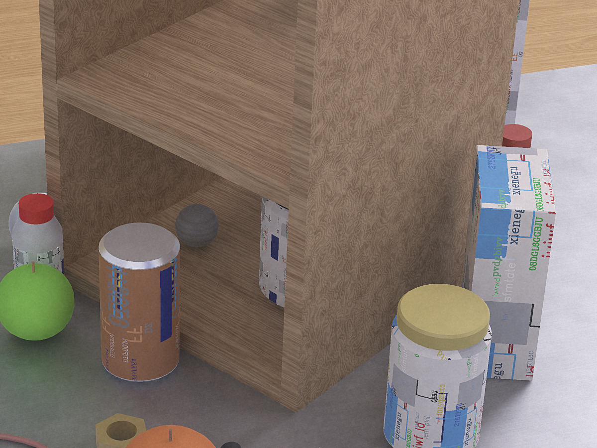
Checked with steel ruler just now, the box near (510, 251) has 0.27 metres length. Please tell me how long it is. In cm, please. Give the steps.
Actual size ≈ 27.0 cm (from the question)
There's nothing to calculate: the length is 27.0 cm.
